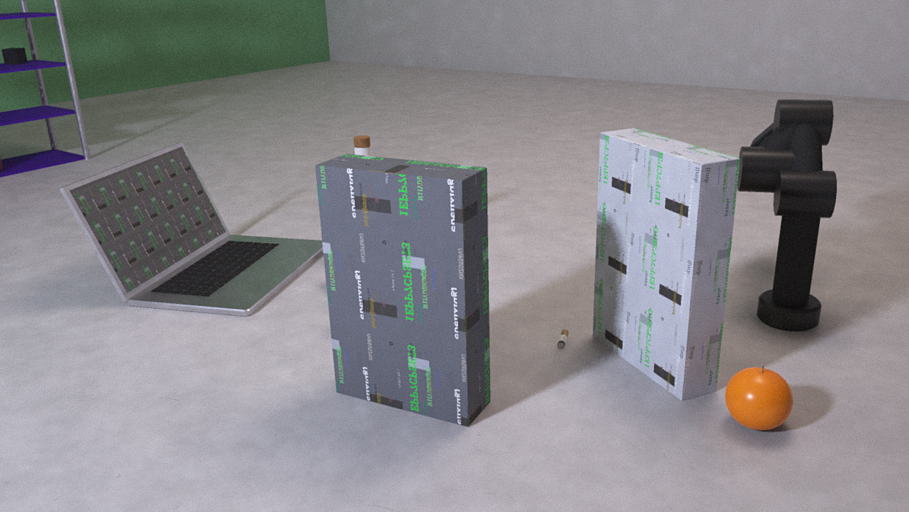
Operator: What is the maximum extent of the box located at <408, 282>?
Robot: approximately 31.3 centimetres
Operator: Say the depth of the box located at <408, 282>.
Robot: approximately 91 centimetres
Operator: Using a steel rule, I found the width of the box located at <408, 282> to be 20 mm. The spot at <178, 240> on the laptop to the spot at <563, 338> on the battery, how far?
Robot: approximately 77 centimetres
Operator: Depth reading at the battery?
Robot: approximately 112.8 centimetres
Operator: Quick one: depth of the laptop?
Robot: approximately 146.5 centimetres
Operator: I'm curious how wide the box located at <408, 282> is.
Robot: Roughly 20.4 centimetres. The 20 mm figure must have the wrong number or unit.
